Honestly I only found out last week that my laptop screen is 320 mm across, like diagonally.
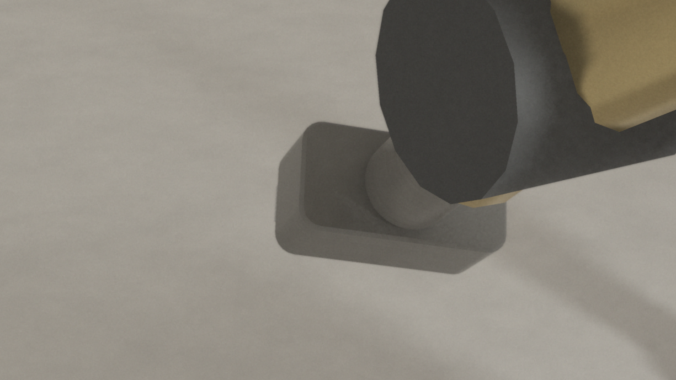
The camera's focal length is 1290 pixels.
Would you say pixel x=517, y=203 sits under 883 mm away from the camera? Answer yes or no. No.
